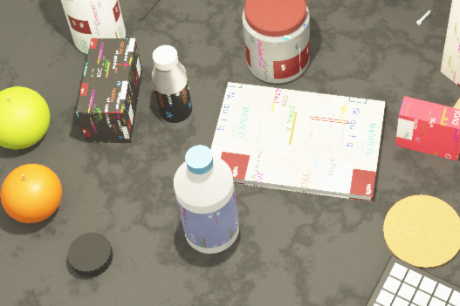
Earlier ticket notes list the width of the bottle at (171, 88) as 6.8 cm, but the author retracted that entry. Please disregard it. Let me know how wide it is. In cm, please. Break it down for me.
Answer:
Depth ≈ 122.3 cm
Edge pixels: (155, 90), (187, 83)
Size in pixels = √((187 - 155)² + (90 - 83)²) = 33 px
Focal length ≈ 960 px
Physical size = depth · size in pixels / focal length = 122.3 · 33 / 960 = 4.2 cm
